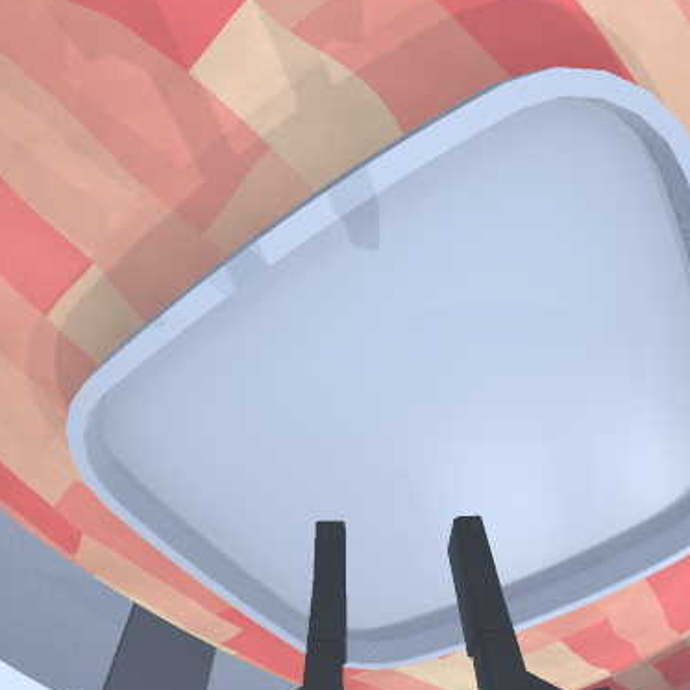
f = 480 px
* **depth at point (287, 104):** 13 cm.
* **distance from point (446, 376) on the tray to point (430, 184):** 6 cm.
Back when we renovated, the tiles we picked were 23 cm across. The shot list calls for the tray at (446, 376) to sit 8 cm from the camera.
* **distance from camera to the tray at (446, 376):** 16 cm.
